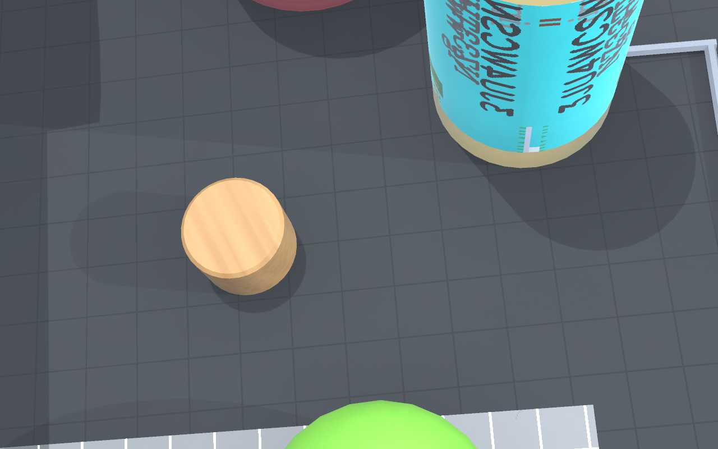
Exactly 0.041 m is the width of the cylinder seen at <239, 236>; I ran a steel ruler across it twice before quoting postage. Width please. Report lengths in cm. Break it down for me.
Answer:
True span = 4.1 cm (as stated)
Answer: 4.1 cm
